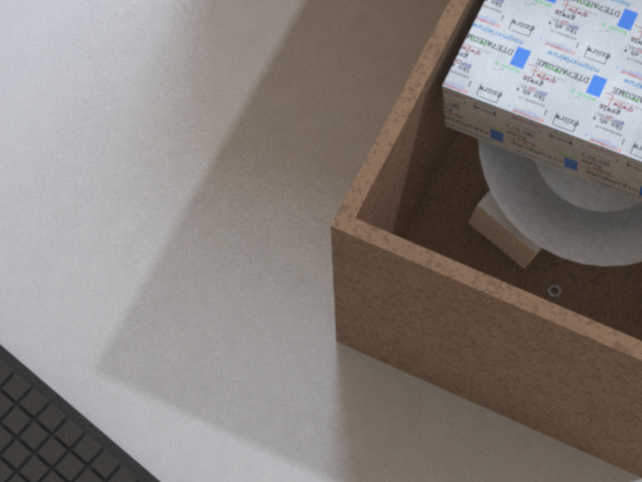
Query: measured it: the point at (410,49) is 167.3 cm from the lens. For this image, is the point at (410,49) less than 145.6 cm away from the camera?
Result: No.
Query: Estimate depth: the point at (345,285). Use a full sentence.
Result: The distance between the lens and the point at (345,285) is 140.5 cm.
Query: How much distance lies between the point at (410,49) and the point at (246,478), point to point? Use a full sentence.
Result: Going straight from the point at (410,49) to the point at (246,478) covers 47.8 cm.
